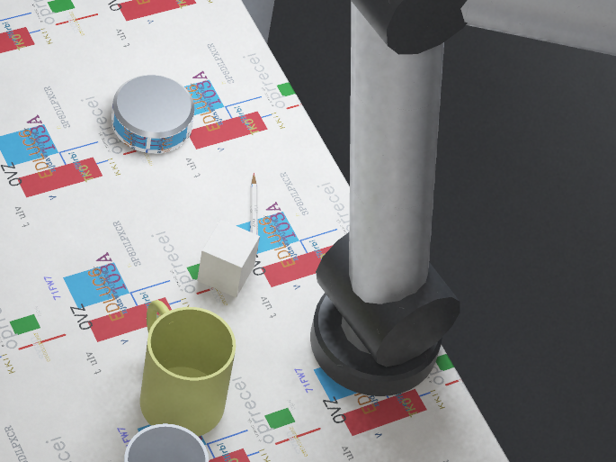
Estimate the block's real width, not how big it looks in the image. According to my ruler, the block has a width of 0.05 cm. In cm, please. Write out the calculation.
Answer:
0.05 cm can't be right, so I'll go by the picture.
Depth ~ 222.9 cm
Endpoints: (204, 248), (251, 268)
Size in the image = sqrt((251 - 204)**2 + (268 - 248)**2) = 51 px
Focal length ~ 2240 px
Actual size = depth * size in the image / focal length = 222.9 * 51 / 2240 = 5.1 cm
